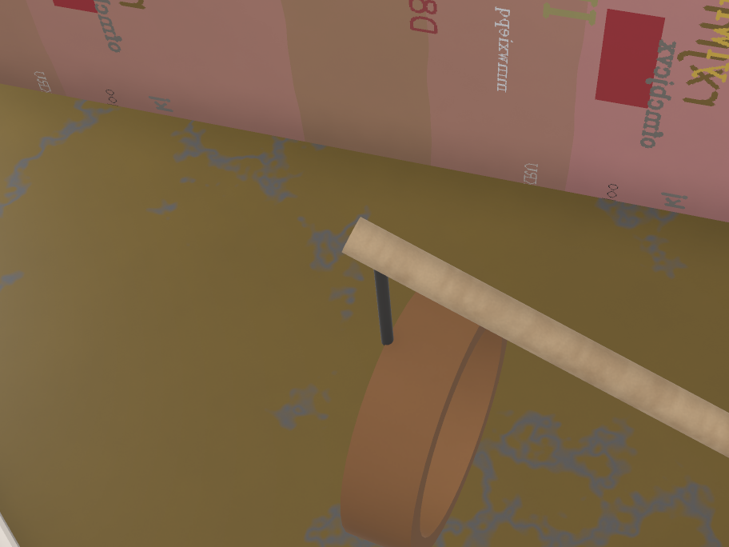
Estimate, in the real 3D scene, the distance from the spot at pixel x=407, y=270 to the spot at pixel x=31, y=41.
about 17.5 inches
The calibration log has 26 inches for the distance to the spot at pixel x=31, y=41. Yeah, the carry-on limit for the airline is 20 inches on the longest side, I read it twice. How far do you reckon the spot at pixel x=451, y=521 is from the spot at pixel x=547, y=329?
about 9.4 inches
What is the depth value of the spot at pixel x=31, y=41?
26 inches
